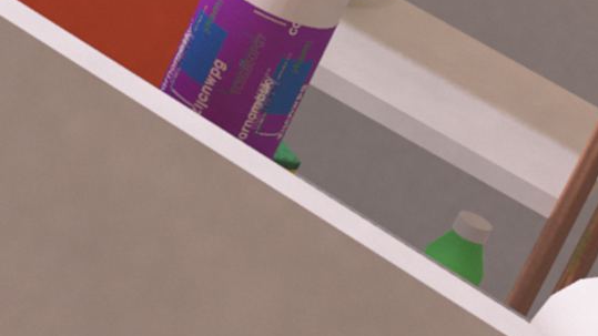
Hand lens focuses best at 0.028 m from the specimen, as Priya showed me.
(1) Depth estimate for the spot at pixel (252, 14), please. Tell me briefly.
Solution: The spot at pixel (252, 14) sits about 2.22 m away.
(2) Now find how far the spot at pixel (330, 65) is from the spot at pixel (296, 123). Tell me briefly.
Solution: Roughly 1.37 m.
